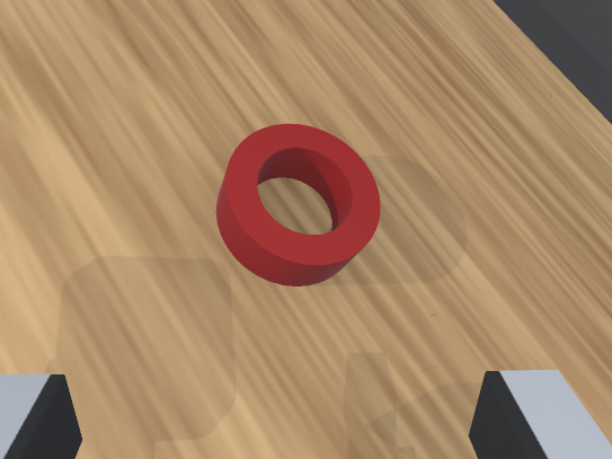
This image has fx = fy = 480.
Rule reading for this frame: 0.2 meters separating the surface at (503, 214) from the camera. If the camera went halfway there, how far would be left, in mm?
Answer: 100 millimeters
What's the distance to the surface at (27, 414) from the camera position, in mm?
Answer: 72 millimeters
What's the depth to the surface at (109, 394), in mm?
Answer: 127 millimeters
